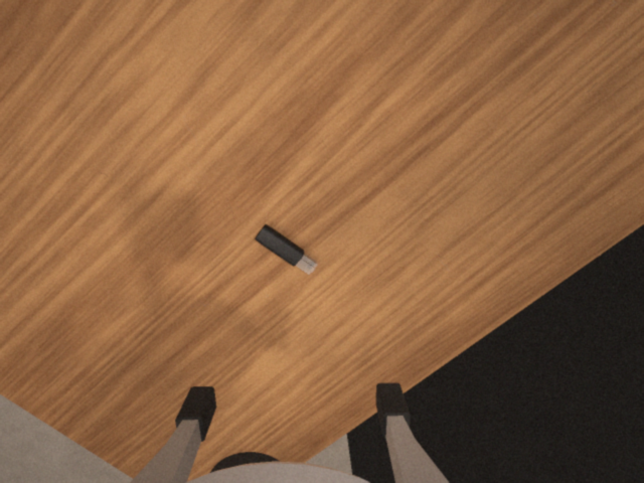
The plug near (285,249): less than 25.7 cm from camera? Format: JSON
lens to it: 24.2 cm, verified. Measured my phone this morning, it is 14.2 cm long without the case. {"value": true}
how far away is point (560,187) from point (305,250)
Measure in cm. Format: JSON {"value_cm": 18.6}
